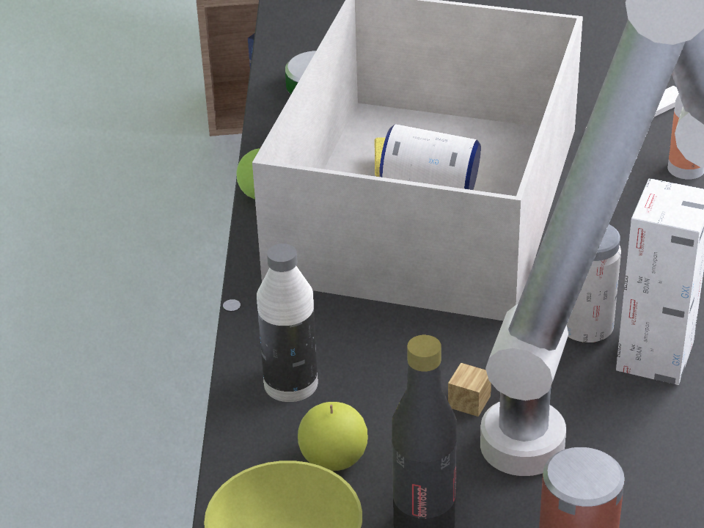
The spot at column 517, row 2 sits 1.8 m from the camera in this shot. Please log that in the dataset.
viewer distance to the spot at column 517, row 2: 1.8 m
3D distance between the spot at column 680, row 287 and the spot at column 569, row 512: 0.2 m
